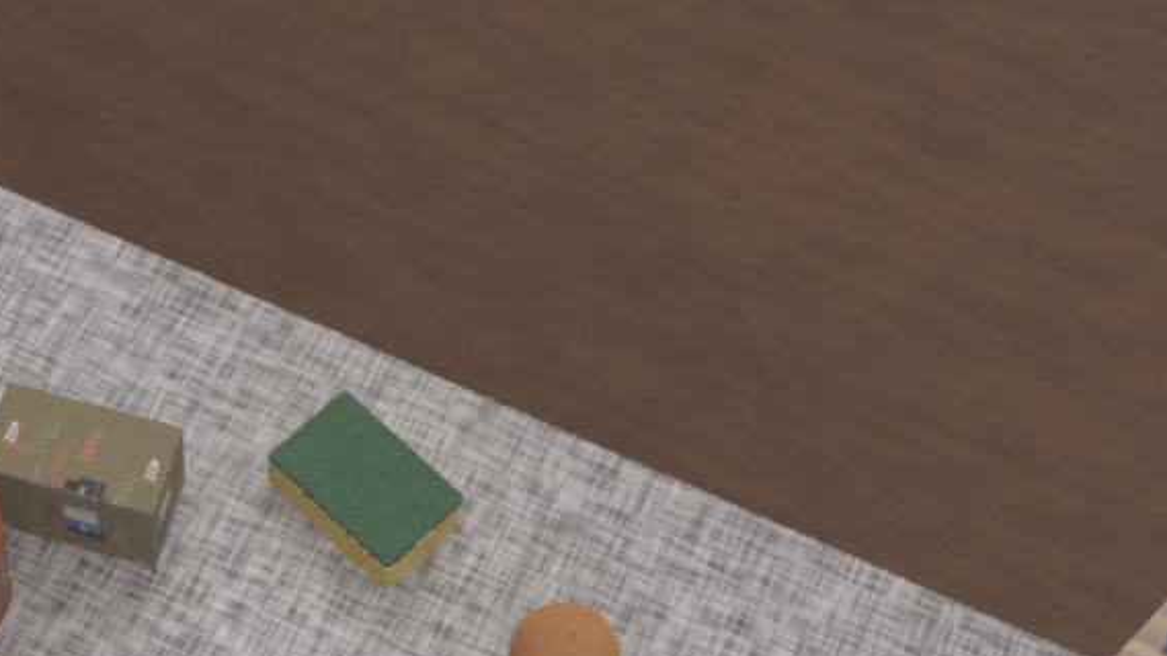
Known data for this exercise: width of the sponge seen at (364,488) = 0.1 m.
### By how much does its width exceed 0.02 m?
0.08 m

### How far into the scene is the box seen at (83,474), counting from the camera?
Approximately 1.86 m

